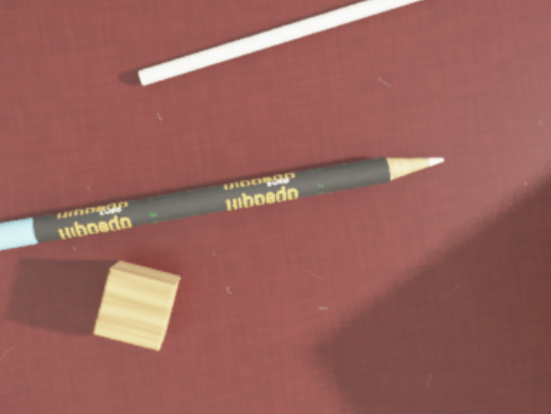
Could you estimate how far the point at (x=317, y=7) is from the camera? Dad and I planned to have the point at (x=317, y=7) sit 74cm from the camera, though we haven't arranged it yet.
roughly 22cm
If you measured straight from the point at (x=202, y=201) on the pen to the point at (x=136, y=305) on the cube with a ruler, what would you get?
roughly 3.9cm
